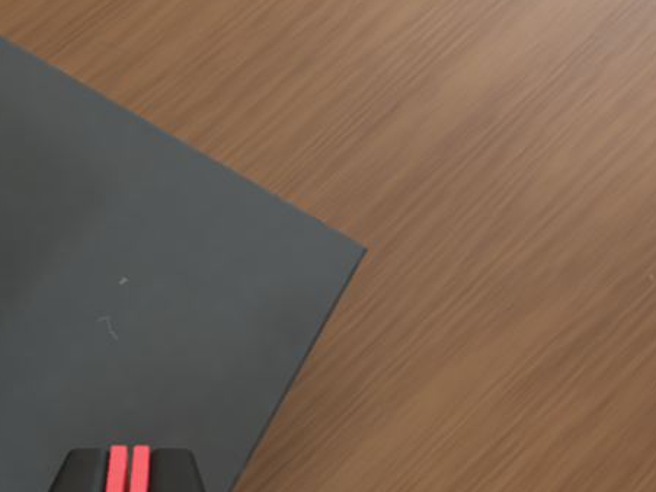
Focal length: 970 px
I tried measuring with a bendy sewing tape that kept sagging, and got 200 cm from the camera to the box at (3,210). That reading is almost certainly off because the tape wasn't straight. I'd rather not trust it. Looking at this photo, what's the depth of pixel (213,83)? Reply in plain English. Around 27.2 cm.
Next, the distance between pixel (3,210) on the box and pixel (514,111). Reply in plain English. ~16.2 cm
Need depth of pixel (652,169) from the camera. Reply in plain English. Somewhere near 28.8 cm.
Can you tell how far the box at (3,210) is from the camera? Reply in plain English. The camera is 17.4 cm from the box at (3,210).
